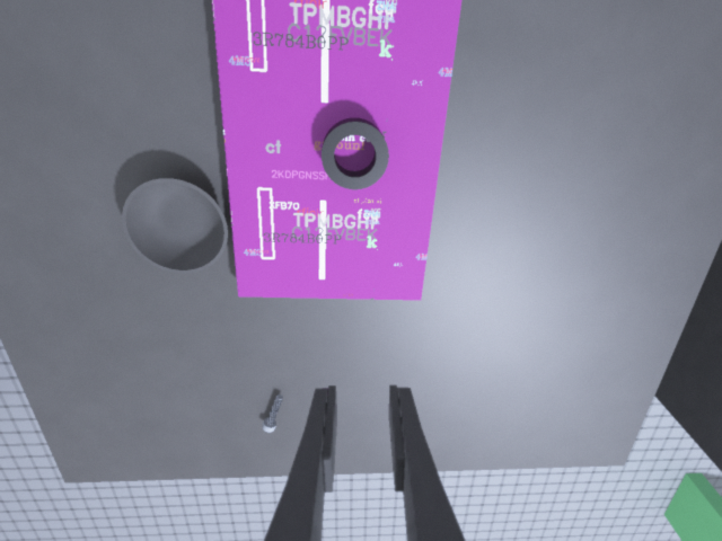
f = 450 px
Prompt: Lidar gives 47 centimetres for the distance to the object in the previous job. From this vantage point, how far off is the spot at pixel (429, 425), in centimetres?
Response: 53.4 centimetres

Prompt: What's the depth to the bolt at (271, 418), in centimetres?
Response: 50.1 centimetres

